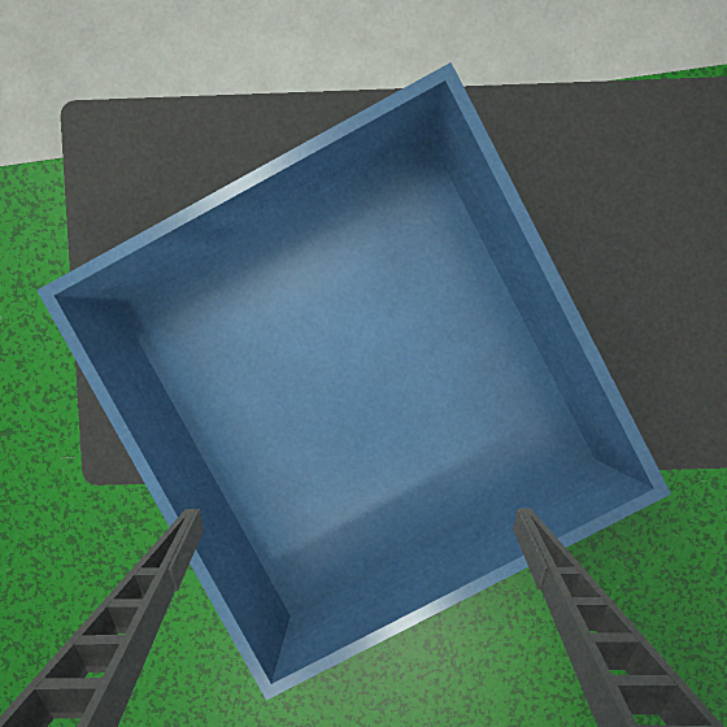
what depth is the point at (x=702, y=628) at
Roughly 30.7cm
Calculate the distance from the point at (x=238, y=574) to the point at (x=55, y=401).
Roughly 18.6cm
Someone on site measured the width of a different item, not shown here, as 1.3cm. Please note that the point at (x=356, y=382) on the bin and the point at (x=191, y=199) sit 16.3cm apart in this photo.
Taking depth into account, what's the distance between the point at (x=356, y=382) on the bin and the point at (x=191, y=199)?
16.3cm
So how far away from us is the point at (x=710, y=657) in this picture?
Roughly 28.1cm
